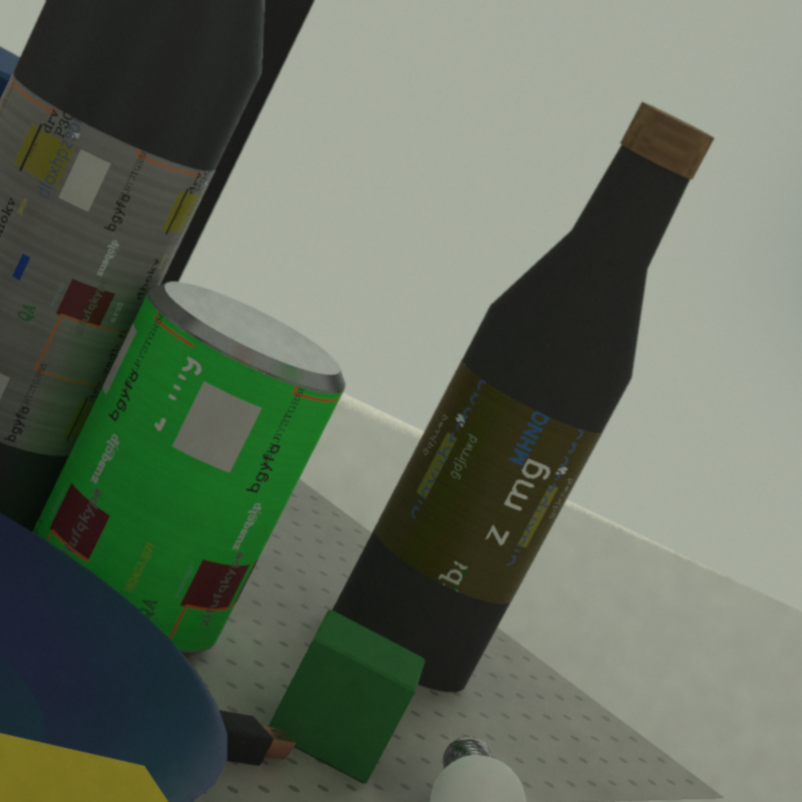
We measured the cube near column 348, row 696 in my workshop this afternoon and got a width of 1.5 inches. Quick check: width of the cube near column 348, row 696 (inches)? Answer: 1.5 inches.
